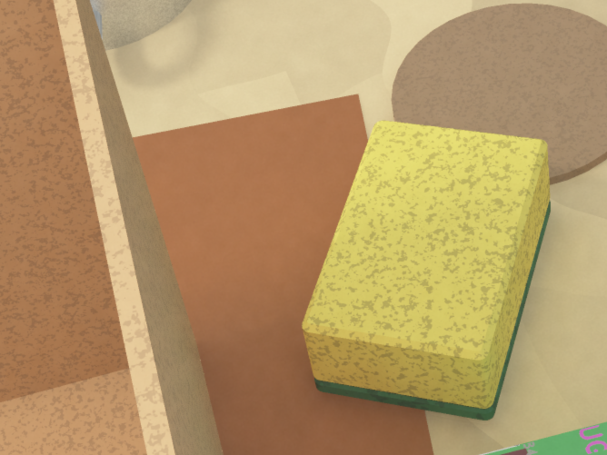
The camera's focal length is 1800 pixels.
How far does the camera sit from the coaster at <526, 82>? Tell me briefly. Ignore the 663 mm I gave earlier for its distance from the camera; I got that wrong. 681 mm, roughly.
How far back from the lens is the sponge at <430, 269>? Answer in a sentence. That's 587 mm.
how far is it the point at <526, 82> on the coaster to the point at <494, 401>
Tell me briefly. roughly 146 mm
